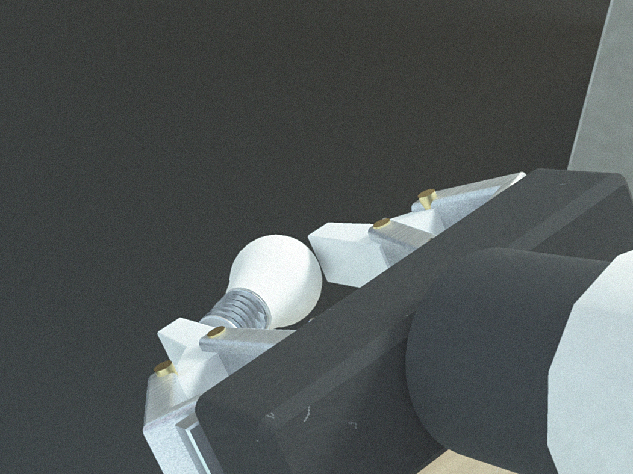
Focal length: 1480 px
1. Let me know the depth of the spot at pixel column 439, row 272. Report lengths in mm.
Around 306 millimetres.
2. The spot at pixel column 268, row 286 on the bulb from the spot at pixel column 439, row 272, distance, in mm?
Around 76 millimetres.
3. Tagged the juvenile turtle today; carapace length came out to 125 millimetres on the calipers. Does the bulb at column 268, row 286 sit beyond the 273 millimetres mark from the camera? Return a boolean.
True
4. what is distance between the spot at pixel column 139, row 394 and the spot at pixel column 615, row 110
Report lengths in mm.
Around 502 millimetres.
